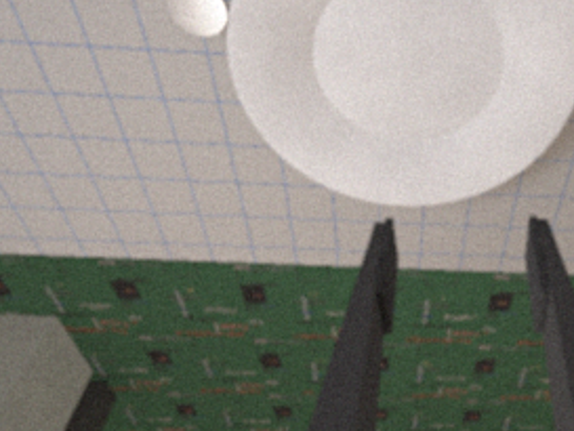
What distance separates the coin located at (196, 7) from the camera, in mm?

261 millimeters.

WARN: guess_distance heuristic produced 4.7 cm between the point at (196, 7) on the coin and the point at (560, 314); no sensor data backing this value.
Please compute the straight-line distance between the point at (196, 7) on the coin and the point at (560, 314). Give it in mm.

216 millimeters.

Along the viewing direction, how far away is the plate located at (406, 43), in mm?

245 millimeters.

